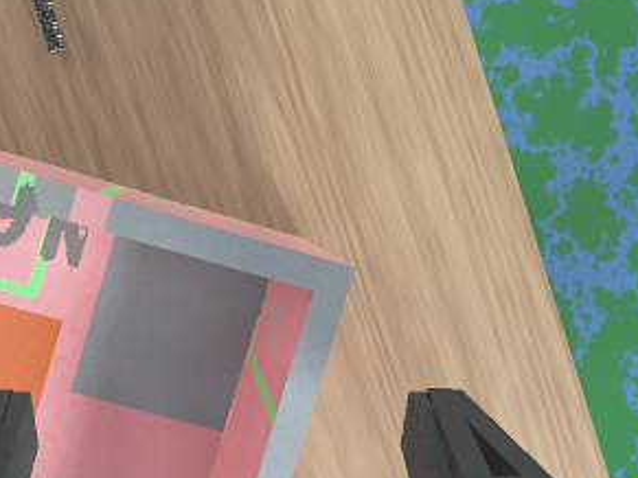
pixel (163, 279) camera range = 137 mm
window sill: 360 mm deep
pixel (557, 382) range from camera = 156 mm
